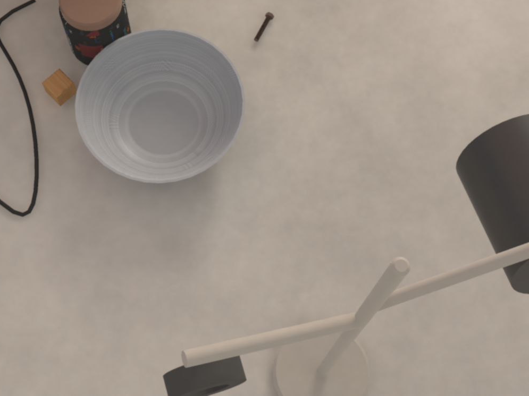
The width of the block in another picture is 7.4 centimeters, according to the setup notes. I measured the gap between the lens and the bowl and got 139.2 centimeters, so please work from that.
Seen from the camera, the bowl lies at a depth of 139.2 centimeters.
